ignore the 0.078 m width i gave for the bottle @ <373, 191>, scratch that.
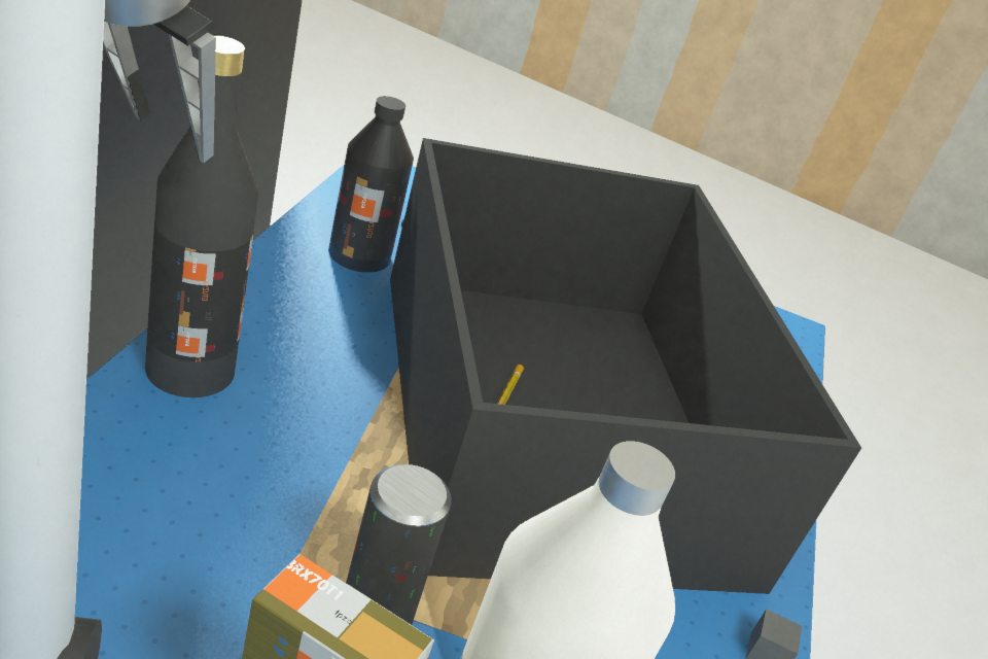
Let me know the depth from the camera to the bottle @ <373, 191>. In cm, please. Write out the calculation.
Physical span ≈ 6.6 cm
Edges: (342, 177), (405, 190)
Apparent span = √((405 − 342)² + (190 − 177)²) = 64 px
Focal length ≈ 990 px
Depth = focal length × physical span / apparent span = 990 × 6.6 / 64 = 102.1 cm
